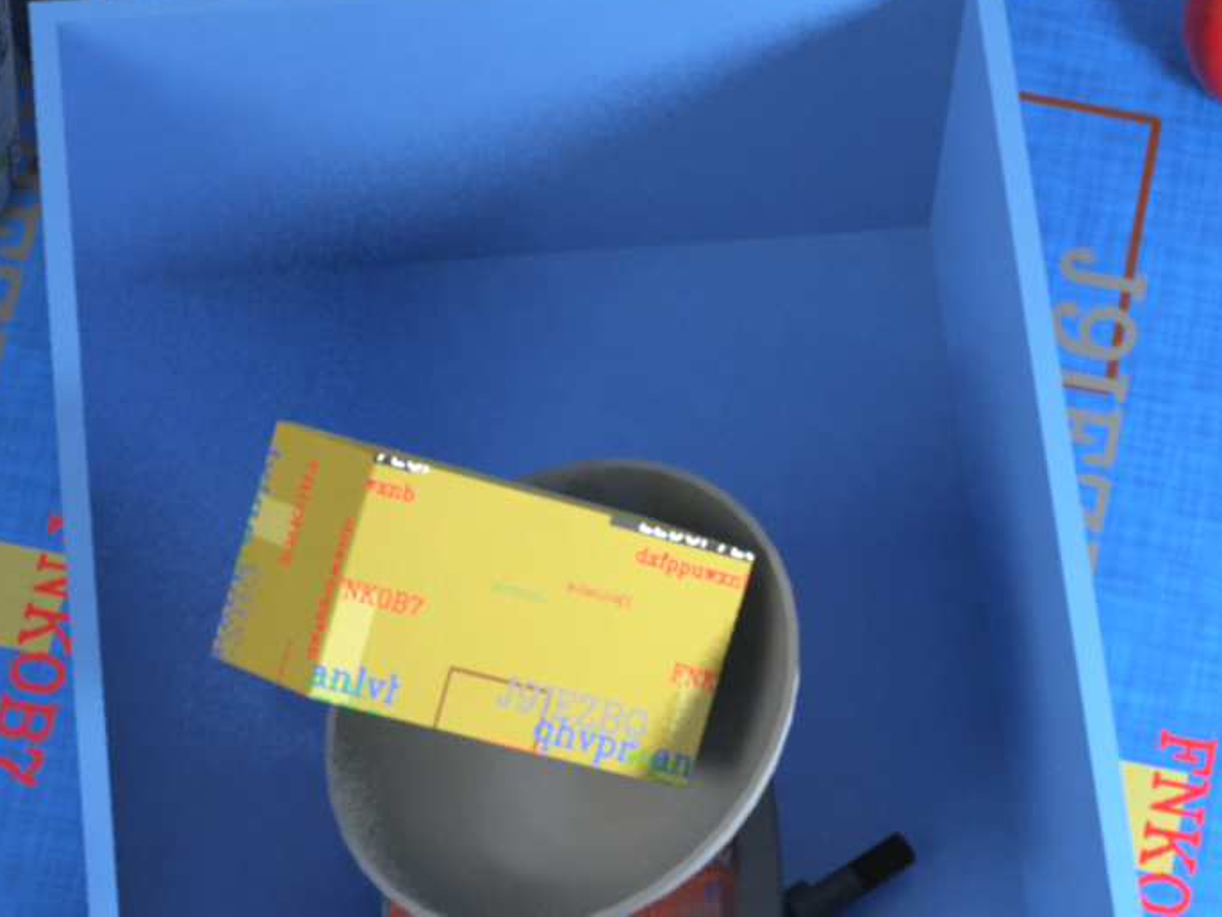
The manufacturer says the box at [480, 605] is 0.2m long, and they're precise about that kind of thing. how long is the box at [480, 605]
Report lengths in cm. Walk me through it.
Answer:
True size ~ 20.0 cm (given)
Answer: 20.0 cm
